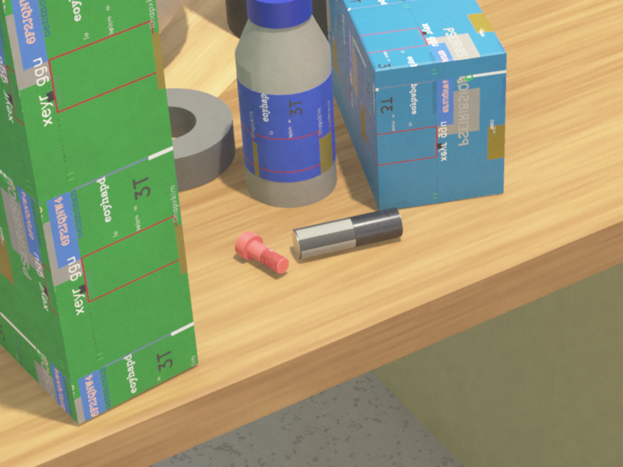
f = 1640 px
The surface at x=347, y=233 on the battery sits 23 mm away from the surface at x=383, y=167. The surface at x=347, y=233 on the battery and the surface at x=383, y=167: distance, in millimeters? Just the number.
23
